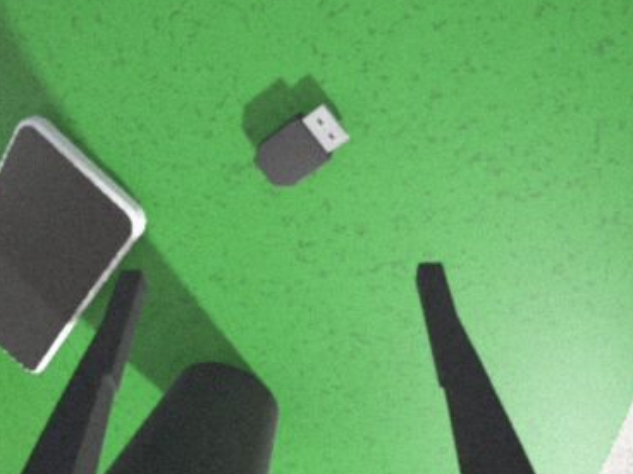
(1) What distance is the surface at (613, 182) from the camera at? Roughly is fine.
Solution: Roughly 17 centimetres.
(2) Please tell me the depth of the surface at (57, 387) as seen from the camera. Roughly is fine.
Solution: The surface at (57, 387) sits about 28 centimetres away.
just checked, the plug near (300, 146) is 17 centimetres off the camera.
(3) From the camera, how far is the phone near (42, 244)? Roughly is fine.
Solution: 21 centimetres from the camera.
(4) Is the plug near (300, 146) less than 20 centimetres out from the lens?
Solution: yes
